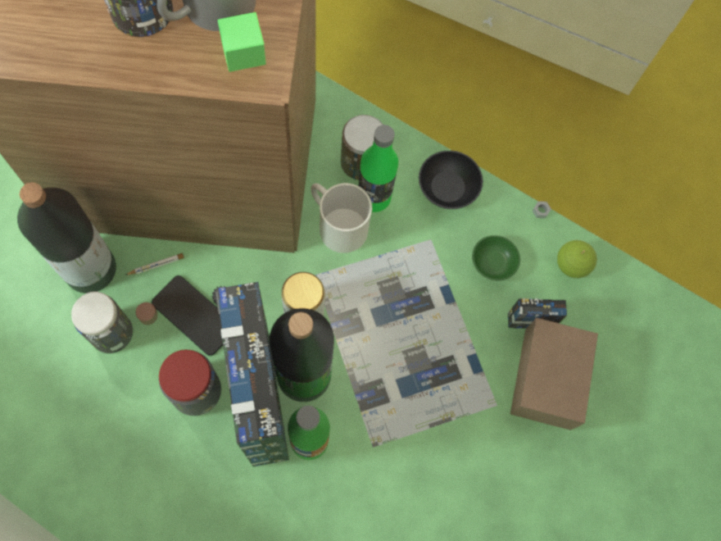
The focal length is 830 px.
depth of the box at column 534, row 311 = 130.5 cm.
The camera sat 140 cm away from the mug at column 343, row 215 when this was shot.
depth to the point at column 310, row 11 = 112.4 cm.
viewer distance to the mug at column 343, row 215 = 140 cm.
